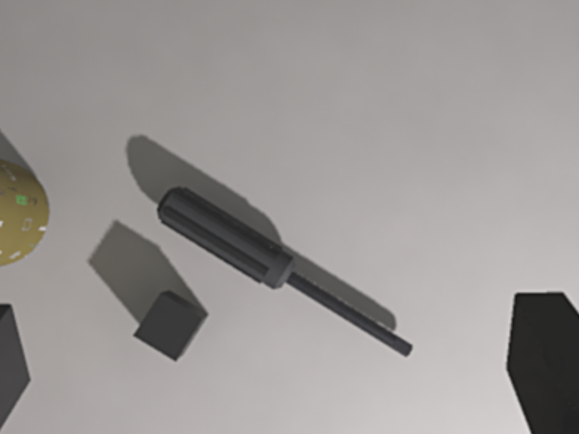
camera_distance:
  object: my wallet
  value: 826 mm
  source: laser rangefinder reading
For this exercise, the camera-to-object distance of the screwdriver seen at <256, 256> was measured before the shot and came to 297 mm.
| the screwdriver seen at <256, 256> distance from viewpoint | 297 mm |
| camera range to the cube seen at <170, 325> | 292 mm |
